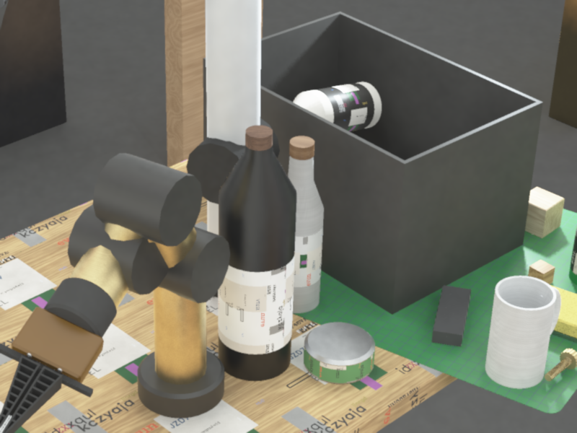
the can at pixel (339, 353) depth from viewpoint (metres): 1.63
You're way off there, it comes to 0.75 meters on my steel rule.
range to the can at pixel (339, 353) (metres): 0.75
